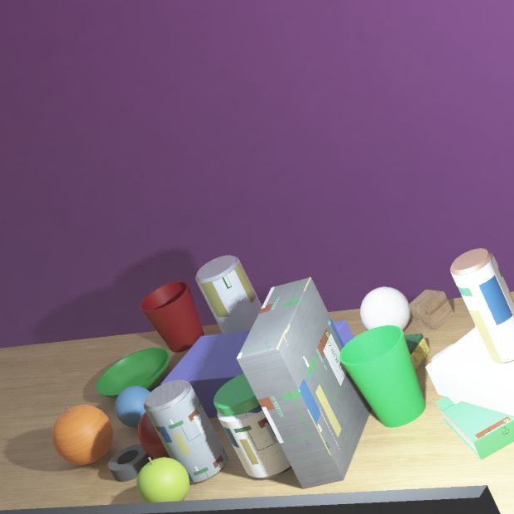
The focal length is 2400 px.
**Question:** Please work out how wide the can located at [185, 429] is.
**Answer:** 0.06 meters.

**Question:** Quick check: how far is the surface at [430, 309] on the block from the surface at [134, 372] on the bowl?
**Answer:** 0.5 meters.

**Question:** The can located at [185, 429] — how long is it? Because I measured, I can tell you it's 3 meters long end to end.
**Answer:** It looks closer to 0.13 meters, so I'd double-check that 3 meters.

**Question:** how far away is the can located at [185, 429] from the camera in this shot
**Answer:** 3.03 meters.

